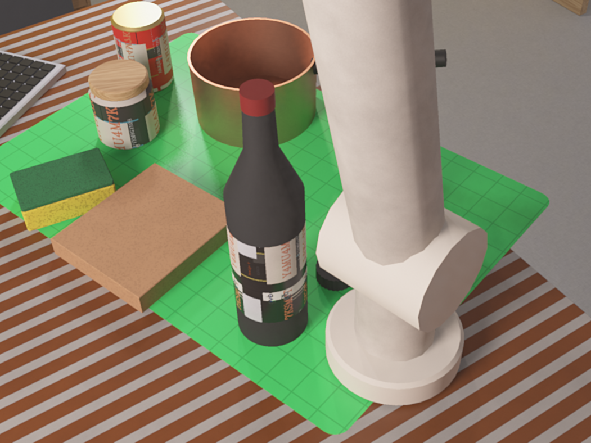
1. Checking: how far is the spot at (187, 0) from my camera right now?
141 cm
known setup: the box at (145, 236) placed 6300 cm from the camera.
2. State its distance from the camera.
6300 cm can't be right. It looks like about 98 cm.
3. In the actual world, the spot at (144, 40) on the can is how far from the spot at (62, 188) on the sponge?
26 cm
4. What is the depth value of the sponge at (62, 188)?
102 cm
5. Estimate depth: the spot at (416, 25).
53 cm
